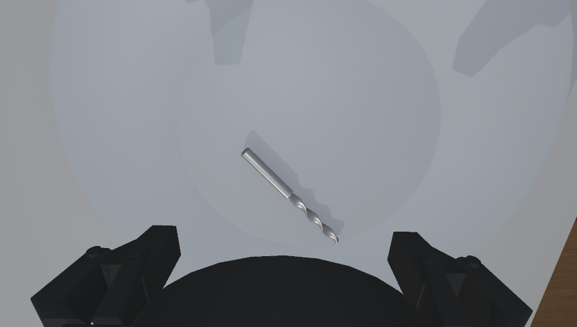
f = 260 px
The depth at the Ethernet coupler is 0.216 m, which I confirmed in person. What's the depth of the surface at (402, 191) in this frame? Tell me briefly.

Depth: 0.155 m.

